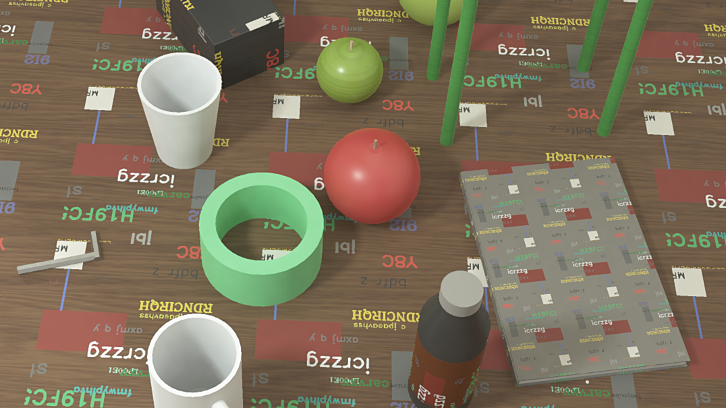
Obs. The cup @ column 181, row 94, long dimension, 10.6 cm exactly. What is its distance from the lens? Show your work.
Physical span ≈ 10.6 cm (from the question)
Endpoints: (169, 54), (204, 162)
Span in the image = √((204 - 169)² + (162 - 54)²) = 114 px
Focal length ≈ 1240 px
Distance = focal length × physical span / span in the image = 1240 × 10.6 / 114 = 115.3 cm
